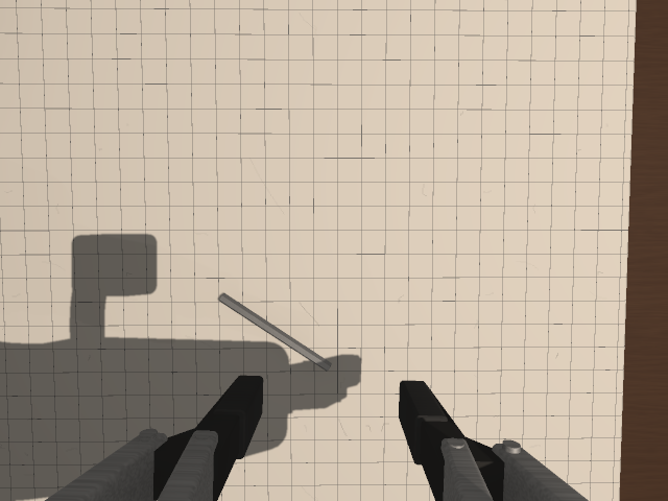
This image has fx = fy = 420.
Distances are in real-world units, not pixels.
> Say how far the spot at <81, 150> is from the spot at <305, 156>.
115 mm
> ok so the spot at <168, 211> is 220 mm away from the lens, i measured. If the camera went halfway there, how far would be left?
110 mm
